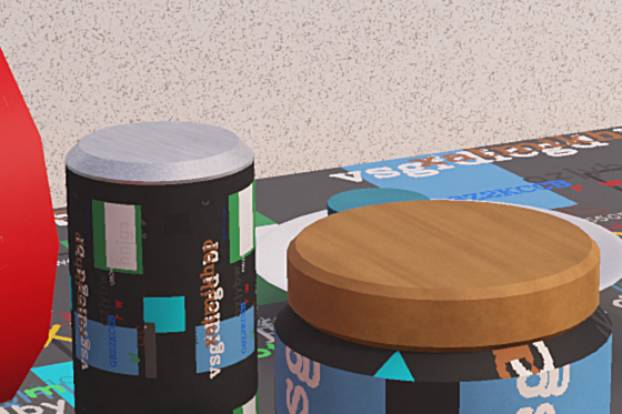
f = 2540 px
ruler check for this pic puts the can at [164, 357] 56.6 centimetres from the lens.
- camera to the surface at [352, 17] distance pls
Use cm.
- 100.8 cm
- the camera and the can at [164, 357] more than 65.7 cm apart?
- No
